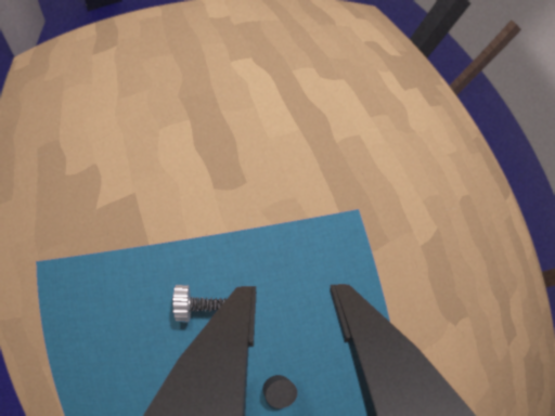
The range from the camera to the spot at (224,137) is 35 cm.
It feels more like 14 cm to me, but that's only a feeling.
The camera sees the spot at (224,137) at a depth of 35 cm.
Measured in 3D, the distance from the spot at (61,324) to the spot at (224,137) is 32 cm.
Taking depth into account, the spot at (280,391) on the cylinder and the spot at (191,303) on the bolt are 13 cm apart.
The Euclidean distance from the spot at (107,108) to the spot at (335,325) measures 44 cm.
